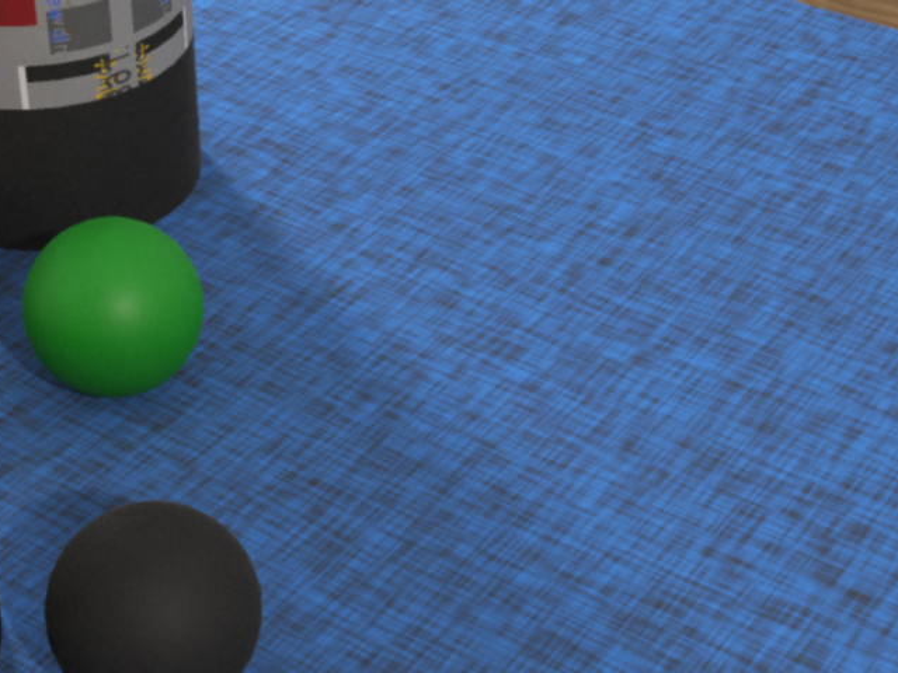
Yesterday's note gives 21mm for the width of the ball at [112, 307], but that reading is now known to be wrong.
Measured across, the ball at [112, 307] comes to 39mm.
